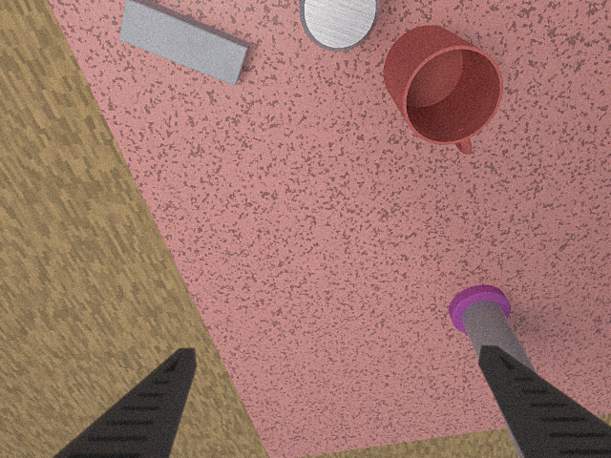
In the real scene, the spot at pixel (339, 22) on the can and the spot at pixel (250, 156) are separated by 9 inches, point to point.
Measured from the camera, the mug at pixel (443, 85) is 20 inches away.
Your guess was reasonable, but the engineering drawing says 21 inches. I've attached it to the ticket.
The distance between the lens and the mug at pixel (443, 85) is 21 inches.
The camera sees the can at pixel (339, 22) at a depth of 15 inches.
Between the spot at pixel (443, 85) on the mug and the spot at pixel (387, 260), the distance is 11 inches.
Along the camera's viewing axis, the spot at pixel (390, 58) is 20 inches out.
